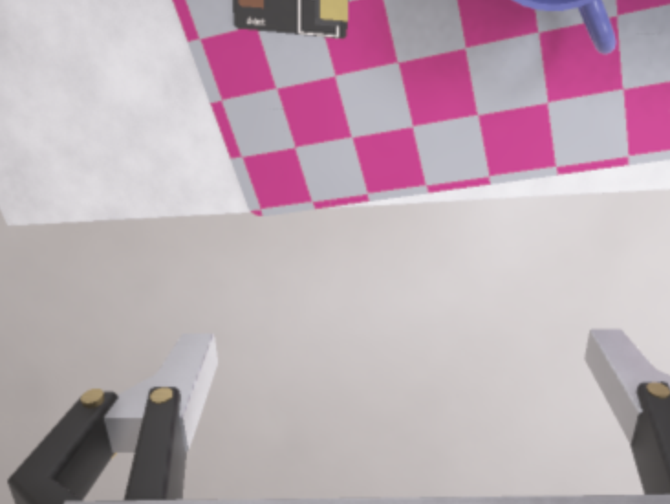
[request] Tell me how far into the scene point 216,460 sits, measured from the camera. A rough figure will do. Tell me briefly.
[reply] The camera is separated from point 216,460 by 206 cm.
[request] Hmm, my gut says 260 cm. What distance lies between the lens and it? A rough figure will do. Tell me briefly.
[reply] Point 216,460 sits 206 cm from the camera.
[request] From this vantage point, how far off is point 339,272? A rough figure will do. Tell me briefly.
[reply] Point 339,272 sits 153 cm from the camera.
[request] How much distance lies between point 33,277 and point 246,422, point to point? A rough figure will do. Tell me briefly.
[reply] Taking depth into account, point 33,277 and point 246,422 are 79 cm apart.
